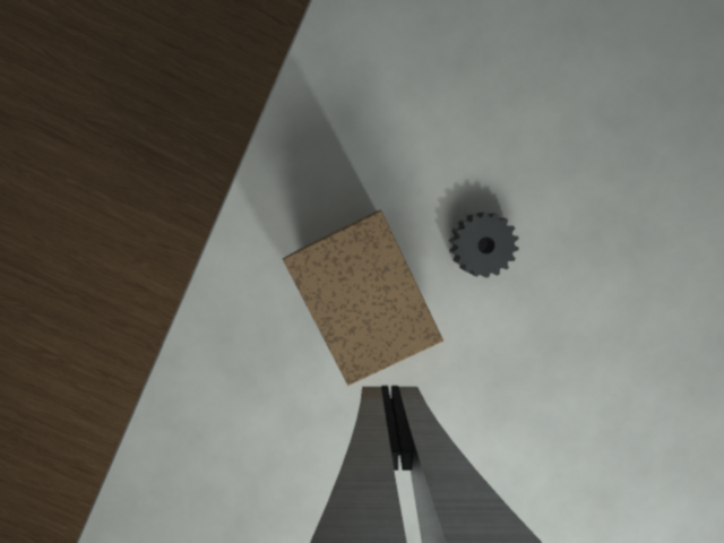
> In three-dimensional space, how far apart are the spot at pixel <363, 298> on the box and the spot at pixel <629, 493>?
11.6 inches
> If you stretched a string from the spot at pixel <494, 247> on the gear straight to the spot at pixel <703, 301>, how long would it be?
6.9 inches
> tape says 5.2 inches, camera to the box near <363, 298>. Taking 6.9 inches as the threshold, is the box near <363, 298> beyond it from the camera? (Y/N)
N
